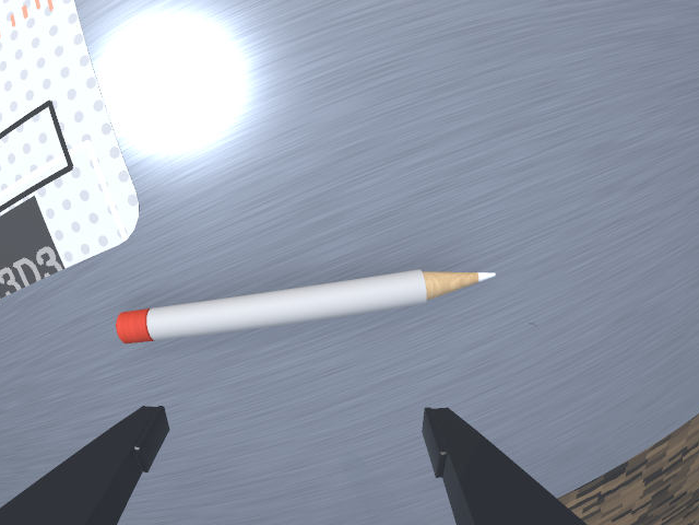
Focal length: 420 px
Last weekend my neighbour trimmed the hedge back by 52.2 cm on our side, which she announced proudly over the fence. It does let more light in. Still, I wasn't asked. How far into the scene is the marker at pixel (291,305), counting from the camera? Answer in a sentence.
The camera is separated from the marker at pixel (291,305) by 14.4 cm.
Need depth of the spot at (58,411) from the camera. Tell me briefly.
The depth at the spot at (58,411) is 16.6 cm.
